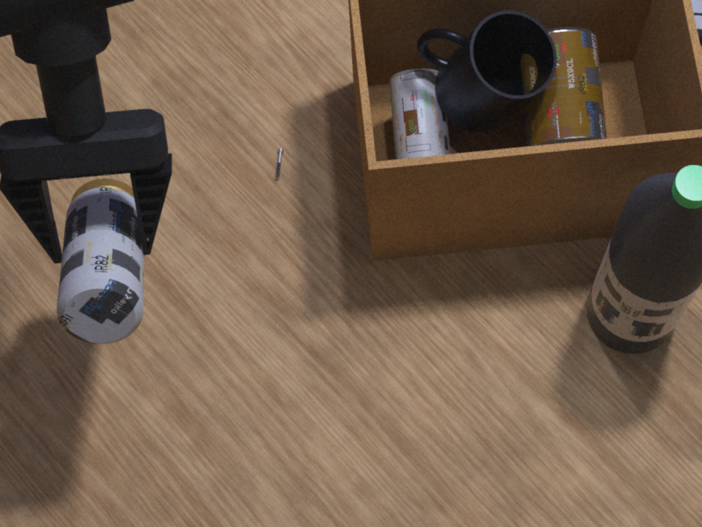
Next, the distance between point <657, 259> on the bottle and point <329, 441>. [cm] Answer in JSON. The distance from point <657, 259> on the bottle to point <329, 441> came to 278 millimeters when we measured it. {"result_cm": 27.8}
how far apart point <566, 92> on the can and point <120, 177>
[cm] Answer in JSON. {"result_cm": 34.2}
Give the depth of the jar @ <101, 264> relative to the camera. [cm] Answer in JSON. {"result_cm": 81.6}
